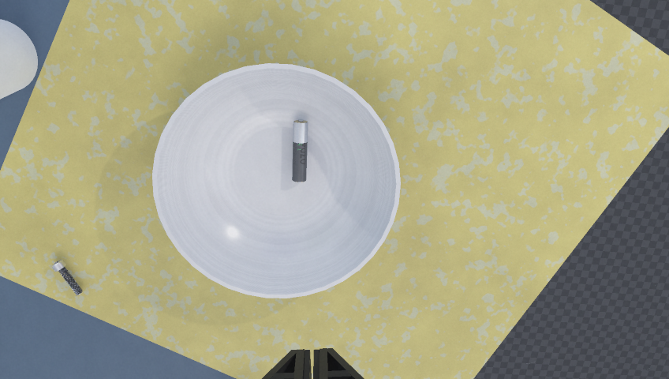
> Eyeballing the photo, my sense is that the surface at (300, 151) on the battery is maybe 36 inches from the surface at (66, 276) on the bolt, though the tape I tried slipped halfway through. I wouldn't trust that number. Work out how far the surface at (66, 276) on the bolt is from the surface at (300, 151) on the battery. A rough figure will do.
Straight line: 8 inches.
